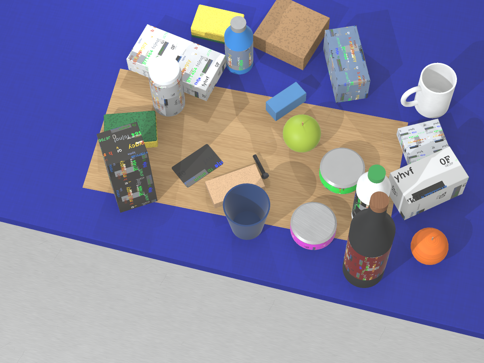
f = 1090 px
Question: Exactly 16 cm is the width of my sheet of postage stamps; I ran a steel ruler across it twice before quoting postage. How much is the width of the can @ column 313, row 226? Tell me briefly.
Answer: About 8 cm across.

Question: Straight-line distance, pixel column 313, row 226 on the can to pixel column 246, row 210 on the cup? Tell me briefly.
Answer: Looks like 13 cm.

